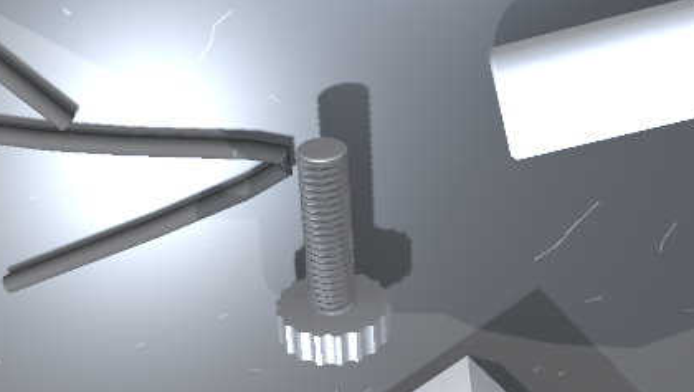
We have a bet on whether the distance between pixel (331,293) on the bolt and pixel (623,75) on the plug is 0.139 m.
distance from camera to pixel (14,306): 0.265 m
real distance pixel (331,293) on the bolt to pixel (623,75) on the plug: 0.085 m
